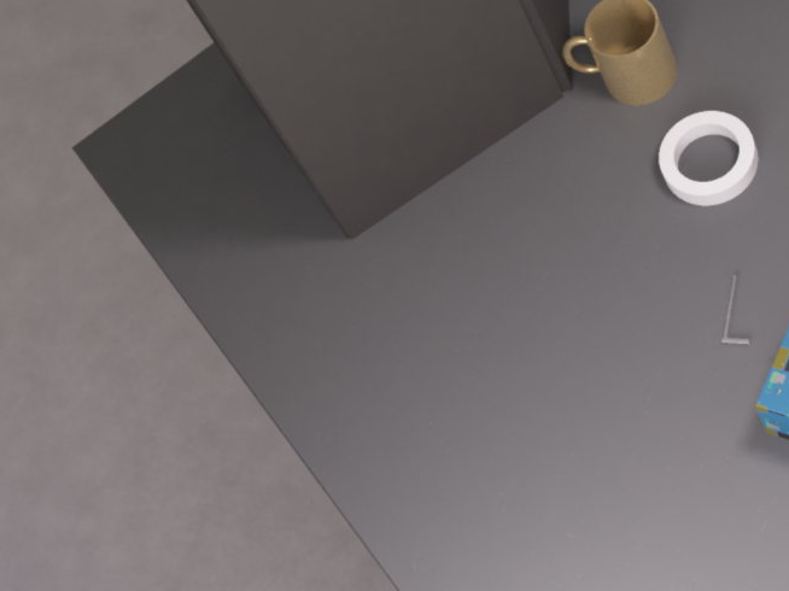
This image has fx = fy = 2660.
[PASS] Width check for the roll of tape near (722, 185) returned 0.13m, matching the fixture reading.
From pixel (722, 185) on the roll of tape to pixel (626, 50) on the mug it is 0.29m.
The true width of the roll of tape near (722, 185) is 0.13m.
